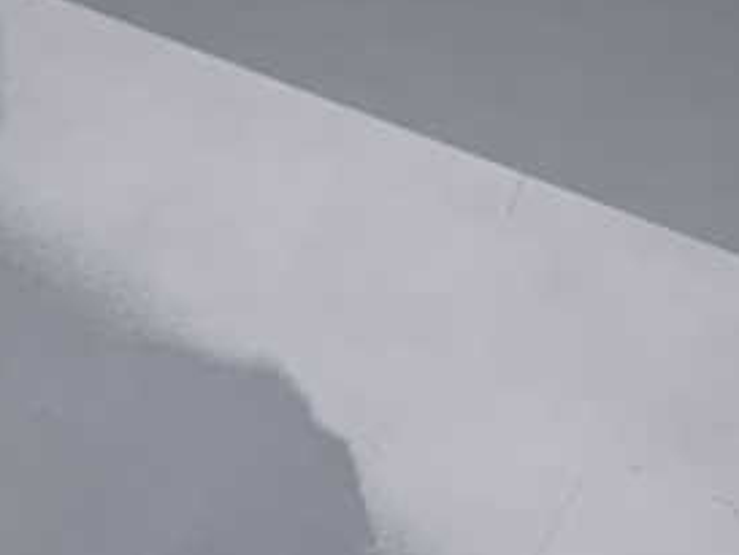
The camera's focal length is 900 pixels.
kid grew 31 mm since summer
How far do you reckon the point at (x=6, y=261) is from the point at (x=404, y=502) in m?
0.118 metres
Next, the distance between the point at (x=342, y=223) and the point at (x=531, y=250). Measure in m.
0.052 metres
